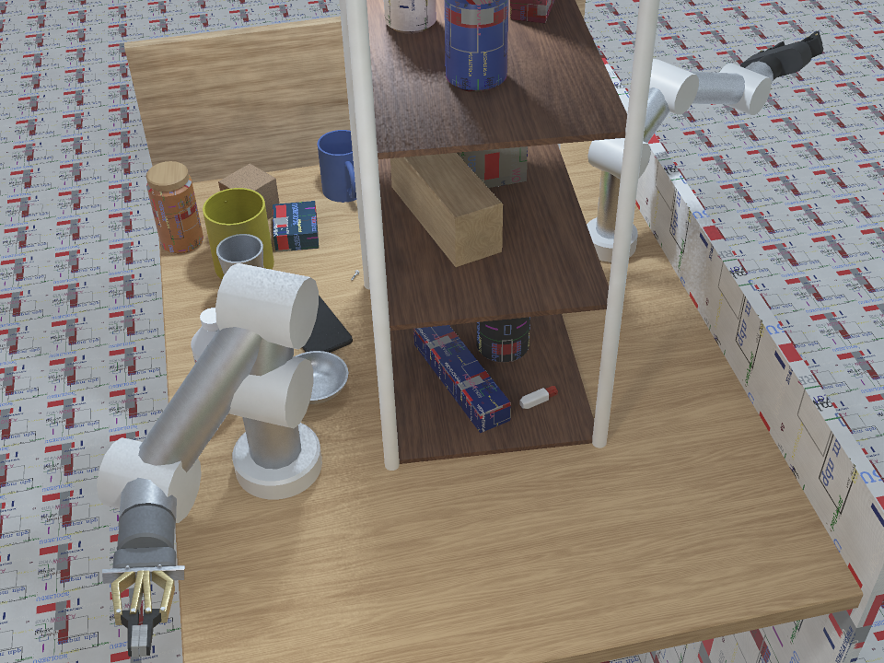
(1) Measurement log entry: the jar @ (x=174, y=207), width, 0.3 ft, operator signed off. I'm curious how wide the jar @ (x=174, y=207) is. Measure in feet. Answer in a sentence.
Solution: For the jar @ (x=174, y=207), the width is 0.3 ft.
